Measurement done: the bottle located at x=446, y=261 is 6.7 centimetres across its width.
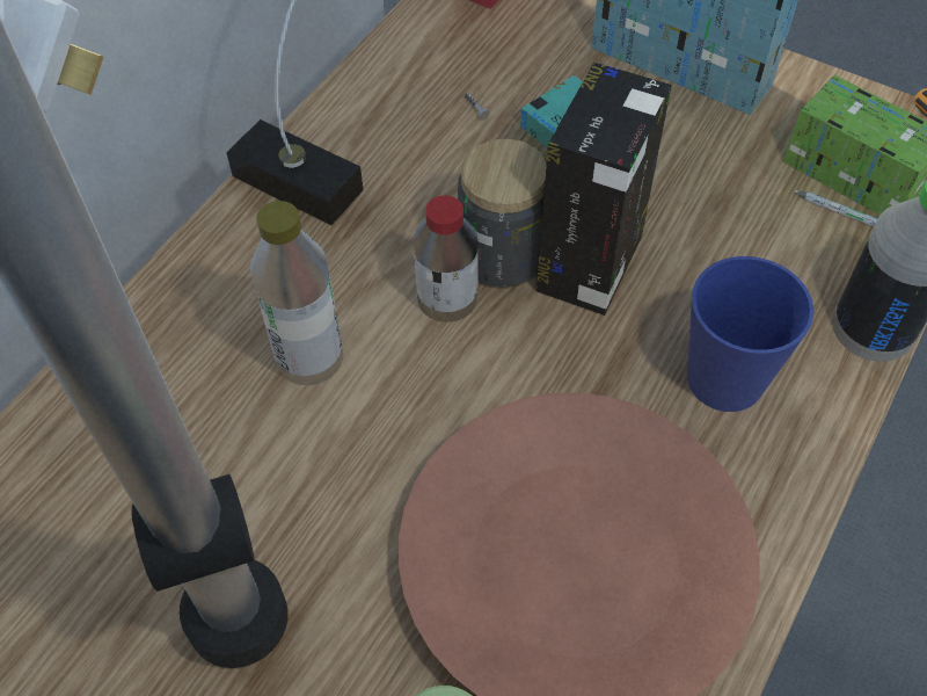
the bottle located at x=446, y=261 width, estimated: 6.7 centimetres
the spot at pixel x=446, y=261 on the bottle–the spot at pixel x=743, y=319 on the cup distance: 33.2 centimetres
